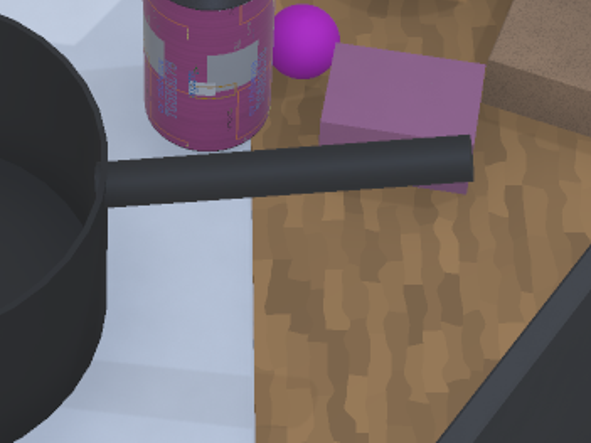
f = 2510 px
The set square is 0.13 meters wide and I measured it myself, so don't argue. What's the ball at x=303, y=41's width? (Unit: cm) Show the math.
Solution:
Depth ≈ 130.6 cm
Edges: (273, 41), (339, 41)
Span in pixels = 339 - 273 = 66 px
True span = depth × span in pixels / focal length = 130.6 × 66 / 2510 = 3.4 cm
